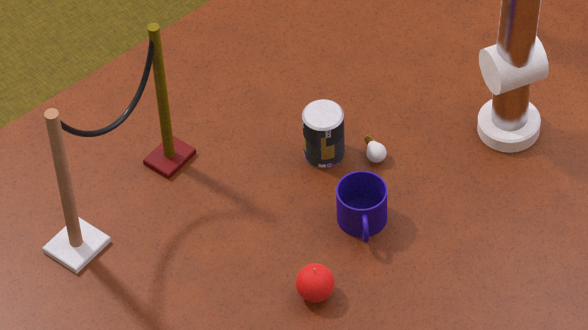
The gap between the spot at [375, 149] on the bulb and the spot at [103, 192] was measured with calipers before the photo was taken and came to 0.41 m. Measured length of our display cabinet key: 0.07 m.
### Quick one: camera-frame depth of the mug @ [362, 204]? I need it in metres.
2.91 m

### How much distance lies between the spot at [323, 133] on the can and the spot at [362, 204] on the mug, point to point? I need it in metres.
0.12 m

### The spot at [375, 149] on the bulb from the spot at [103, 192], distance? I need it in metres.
0.41 m

